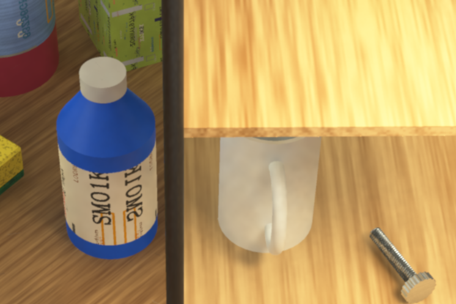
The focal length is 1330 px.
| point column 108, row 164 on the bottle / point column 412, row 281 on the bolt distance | 22 centimetres |
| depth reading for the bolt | 89 centimetres |
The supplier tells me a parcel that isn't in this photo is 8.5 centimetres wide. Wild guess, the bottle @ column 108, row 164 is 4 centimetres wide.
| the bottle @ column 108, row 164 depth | 86 centimetres |
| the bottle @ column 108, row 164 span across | 6 centimetres |
